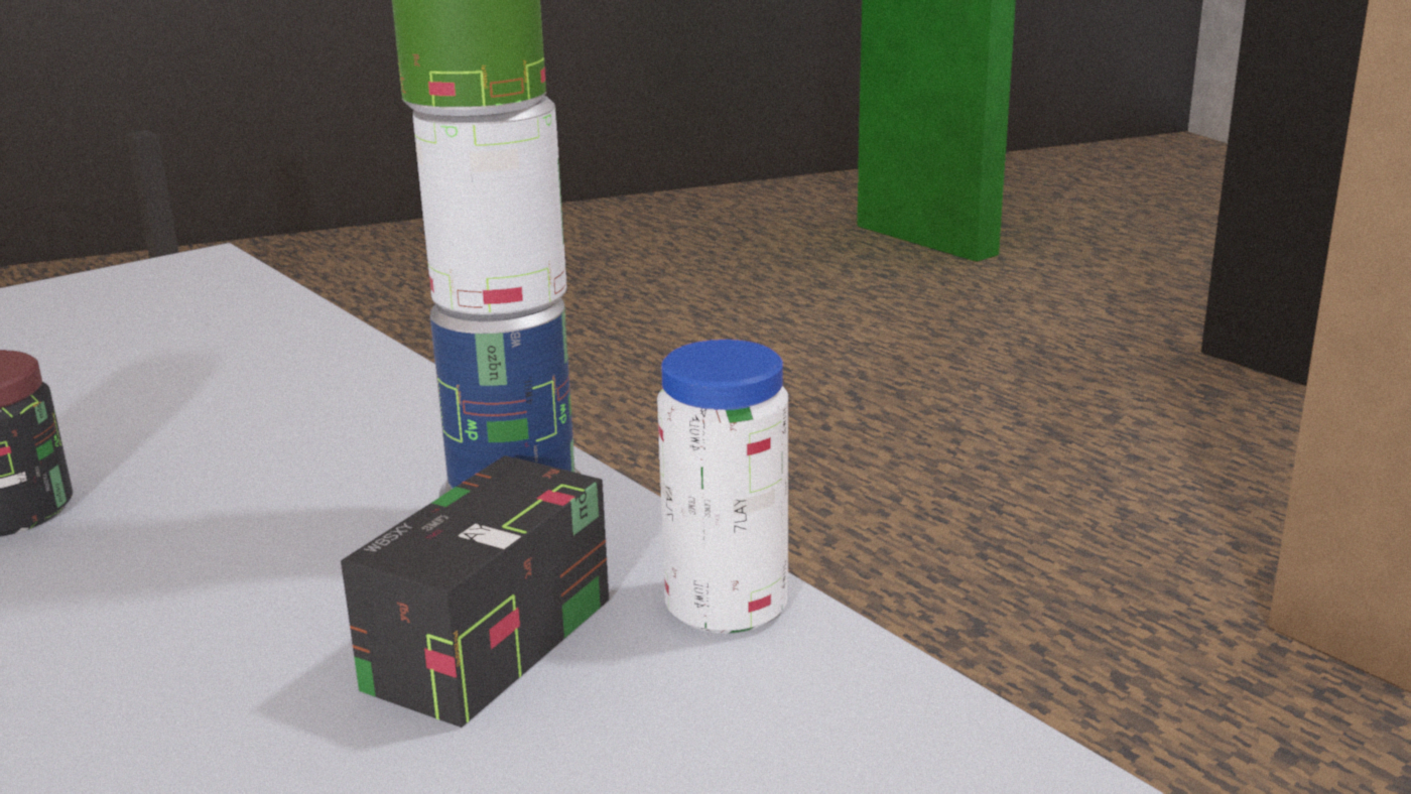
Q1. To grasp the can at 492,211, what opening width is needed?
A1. Around 2.8 inches, I'd say.

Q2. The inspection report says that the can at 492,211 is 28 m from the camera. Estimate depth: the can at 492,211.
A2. That 28 m doesn't fit this picture. I'd estimate 28.3 inches.

